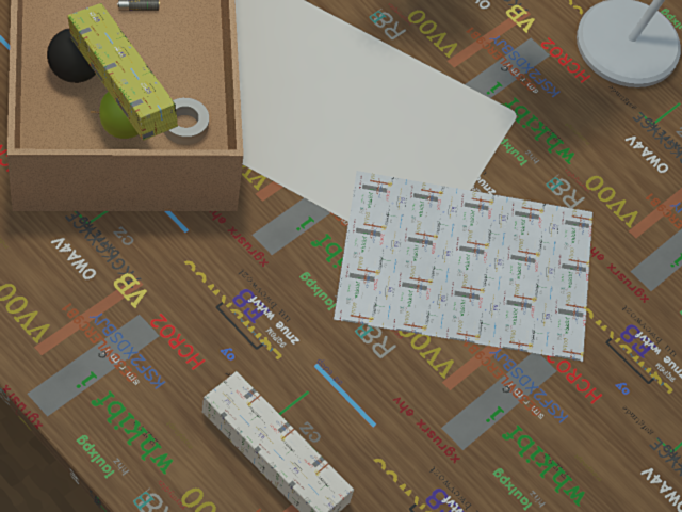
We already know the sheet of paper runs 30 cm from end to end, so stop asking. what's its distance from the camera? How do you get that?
Real size = 30.0 cm (as stated)
Opposite edges: (345, 245), (587, 285)
Apparent size = sqrt((587 - 345)^2 + (285 - 245)^2) = 245 px
Focal length: about 1740 px
Depth = focal length * real size / apparent size = 1740 * 30.0 / 245 = 213.1 cm
